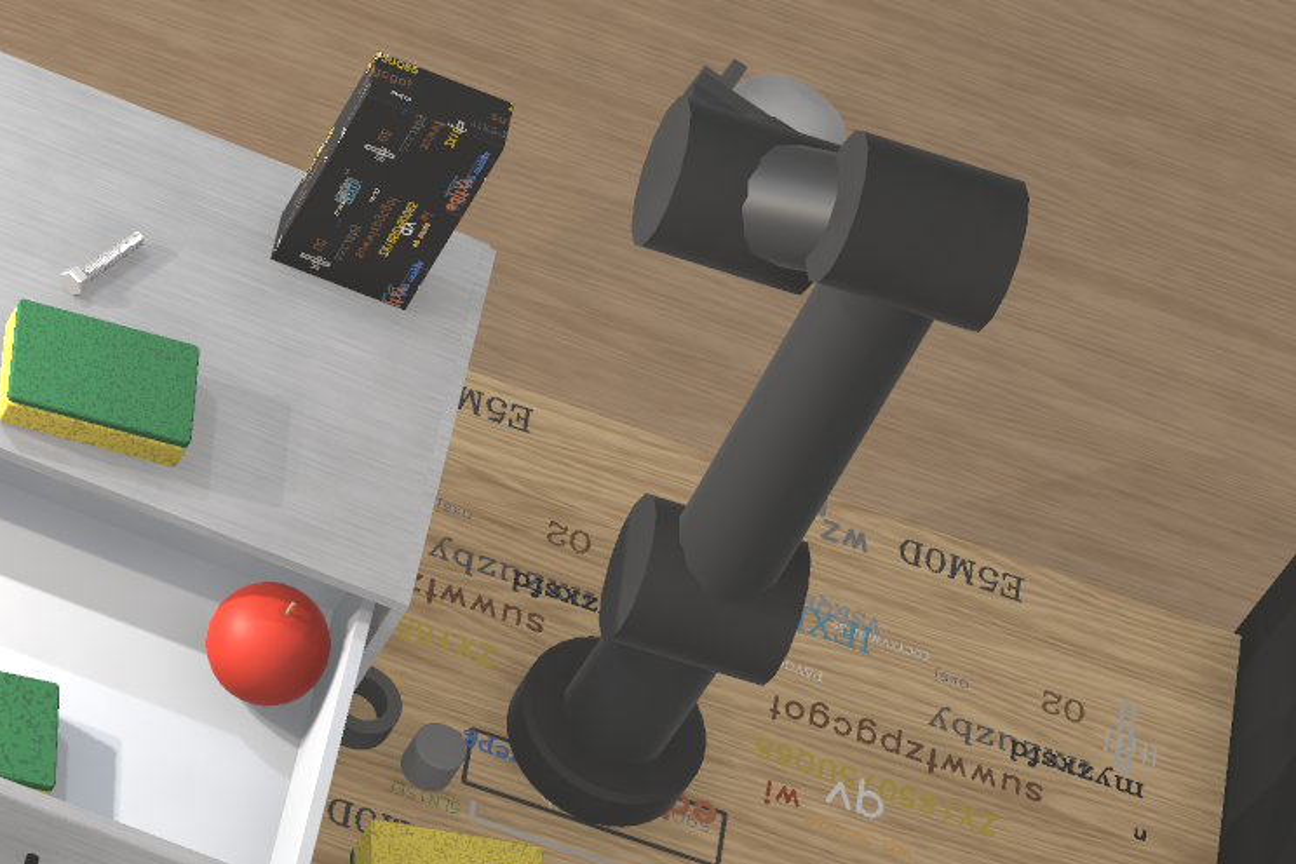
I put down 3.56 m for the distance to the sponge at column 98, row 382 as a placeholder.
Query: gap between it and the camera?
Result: Roughly 5.11 m.
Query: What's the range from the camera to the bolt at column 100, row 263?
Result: Its depth is about 5.18 m.
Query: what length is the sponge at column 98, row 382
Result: Roughly 0.12 m at its longest.
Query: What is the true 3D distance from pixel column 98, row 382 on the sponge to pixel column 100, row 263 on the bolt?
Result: roughly 0.1 m
